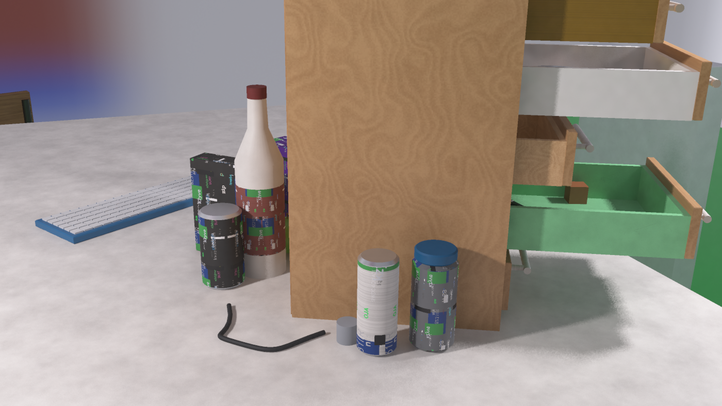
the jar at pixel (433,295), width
2.3 in
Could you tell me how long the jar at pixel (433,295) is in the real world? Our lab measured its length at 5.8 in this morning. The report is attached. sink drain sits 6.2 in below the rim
5.8 in
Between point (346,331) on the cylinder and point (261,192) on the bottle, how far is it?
10.7 in
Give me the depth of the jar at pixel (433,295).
36.3 in
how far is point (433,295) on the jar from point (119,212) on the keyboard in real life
28.9 in
